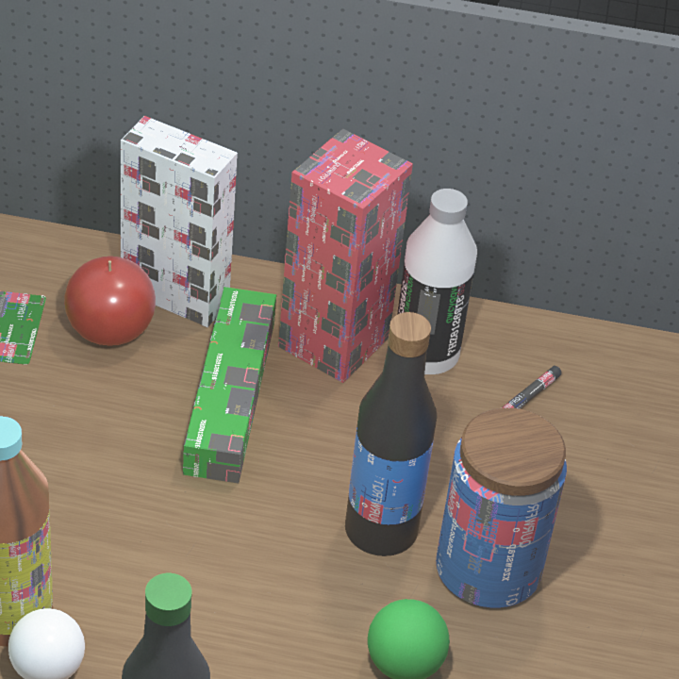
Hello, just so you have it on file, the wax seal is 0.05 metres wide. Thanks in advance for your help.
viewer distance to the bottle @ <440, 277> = 1.7 metres.
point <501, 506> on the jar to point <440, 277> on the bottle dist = 0.26 metres.
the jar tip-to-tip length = 0.16 metres.
